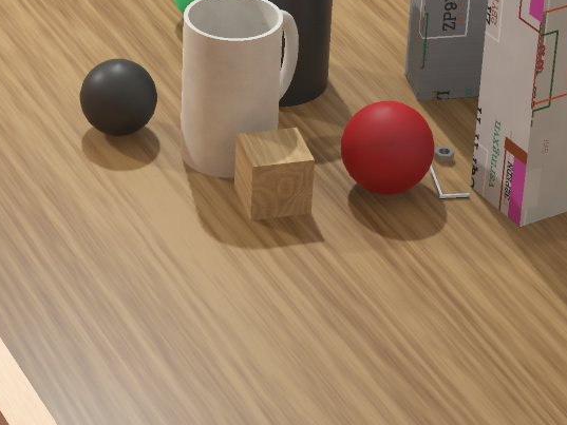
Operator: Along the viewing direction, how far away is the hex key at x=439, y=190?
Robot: 184 cm.
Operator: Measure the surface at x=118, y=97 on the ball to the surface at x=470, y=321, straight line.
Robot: 32 cm.
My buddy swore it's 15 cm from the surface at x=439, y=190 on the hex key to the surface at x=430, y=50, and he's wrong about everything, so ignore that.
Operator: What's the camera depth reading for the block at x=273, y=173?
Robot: 179 cm.
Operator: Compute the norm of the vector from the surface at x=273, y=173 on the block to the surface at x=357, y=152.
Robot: 6 cm.
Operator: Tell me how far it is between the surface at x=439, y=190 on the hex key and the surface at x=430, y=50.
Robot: 14 cm.
